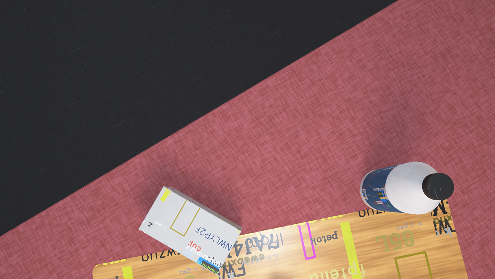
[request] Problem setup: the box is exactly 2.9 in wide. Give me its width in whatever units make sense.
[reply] 2.9 in.
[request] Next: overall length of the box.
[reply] 5.1 in.
